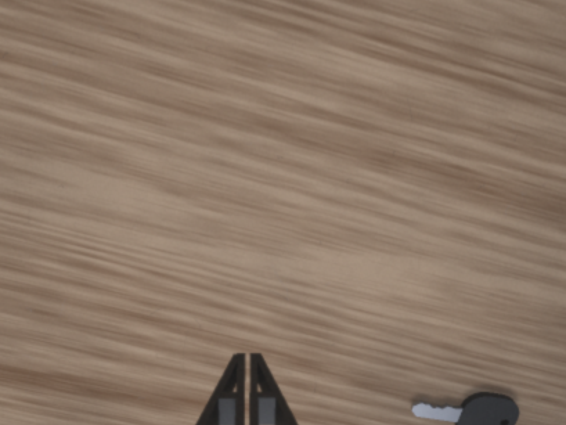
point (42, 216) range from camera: 16.6 centimeters
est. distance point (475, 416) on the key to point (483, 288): 6.4 centimeters
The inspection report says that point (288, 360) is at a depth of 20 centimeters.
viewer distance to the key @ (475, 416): 21.2 centimeters
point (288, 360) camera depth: 20 centimeters
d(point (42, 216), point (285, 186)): 9.6 centimeters
